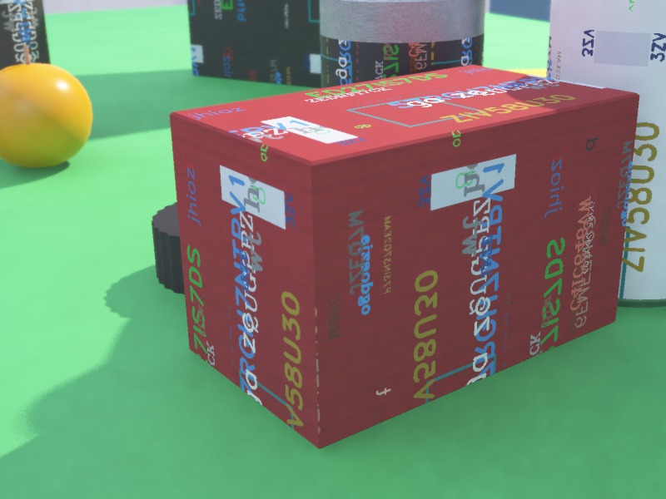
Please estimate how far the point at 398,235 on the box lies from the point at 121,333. 12 centimeters.
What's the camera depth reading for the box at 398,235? 23.1 centimeters.
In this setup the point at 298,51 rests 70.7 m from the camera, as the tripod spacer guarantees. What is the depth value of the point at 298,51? 70.7 m can't be right. It looks like about 70.7 centimeters.
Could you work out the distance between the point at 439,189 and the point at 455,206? 0.9 centimeters.
